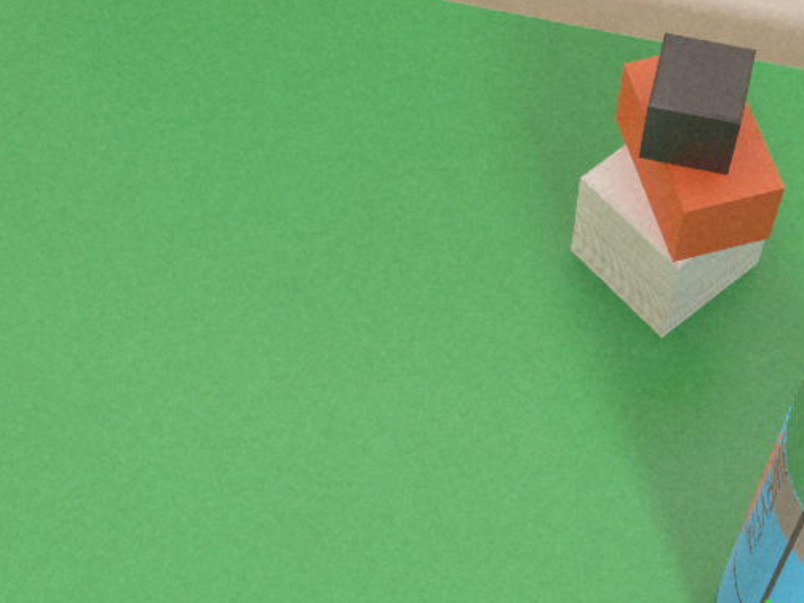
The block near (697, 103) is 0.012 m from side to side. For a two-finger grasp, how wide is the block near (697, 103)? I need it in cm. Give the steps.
True size ~ 1.2 cm (your figure)
Answer: 1.2 cm
